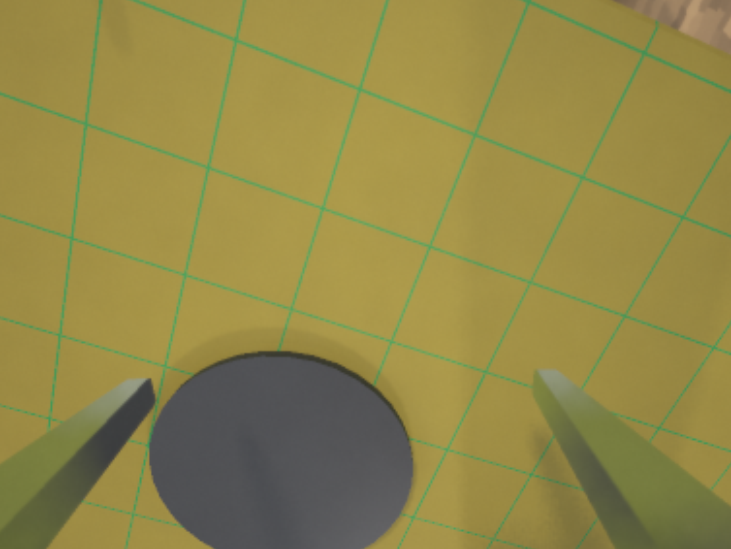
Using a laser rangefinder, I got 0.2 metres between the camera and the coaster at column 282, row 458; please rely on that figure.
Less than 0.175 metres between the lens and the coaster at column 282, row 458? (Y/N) N.
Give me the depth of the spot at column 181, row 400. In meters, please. 0.193
